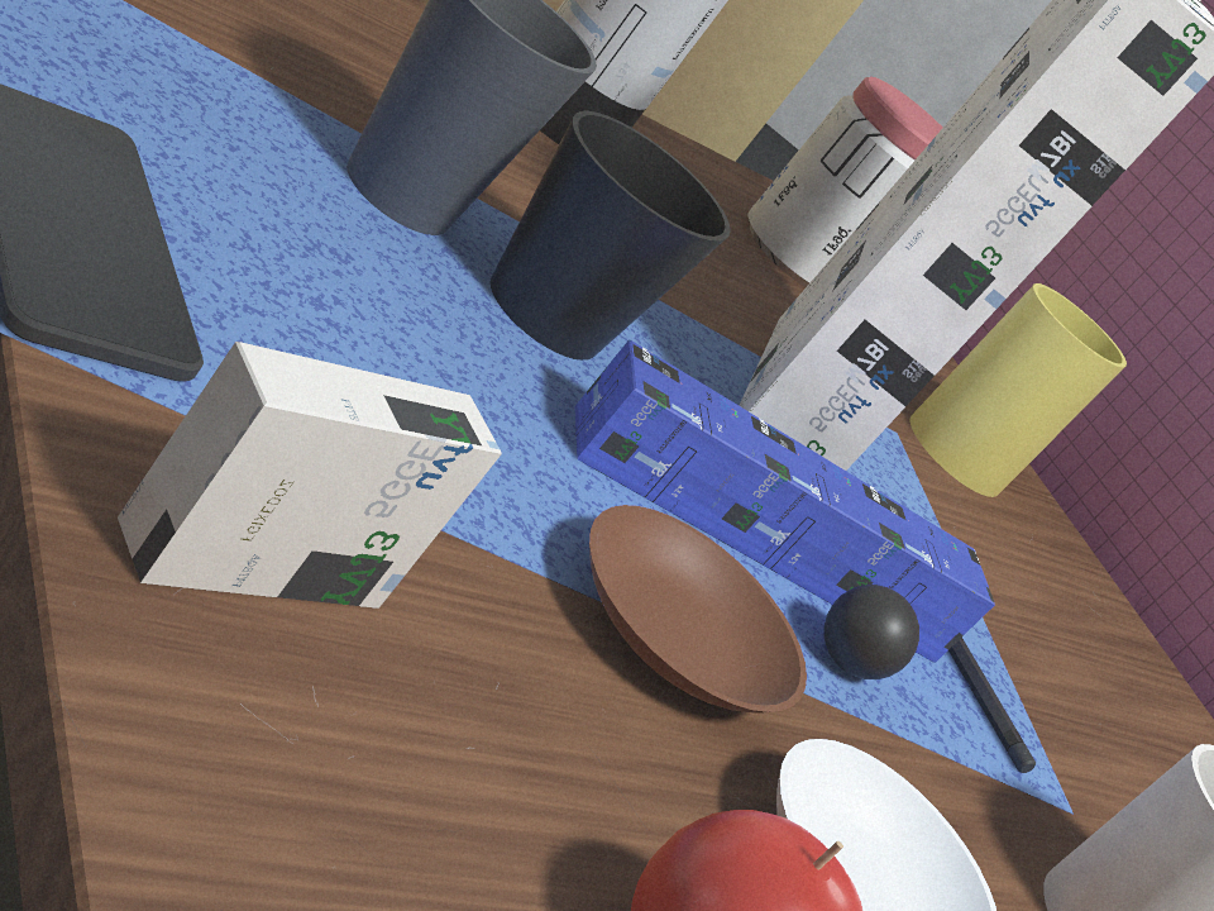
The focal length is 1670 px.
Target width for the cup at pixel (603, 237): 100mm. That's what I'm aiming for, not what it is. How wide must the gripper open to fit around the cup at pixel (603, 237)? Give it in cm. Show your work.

Depth ≈ 74.7 cm
Opposite edges: (539, 183), (656, 300)
Size in the image = √((656 - 539)² + (300 - 183)²) = 165 px
True size = depth · size in the image / focal length = 74.7 · 165 / 1670 = 7.4 cm
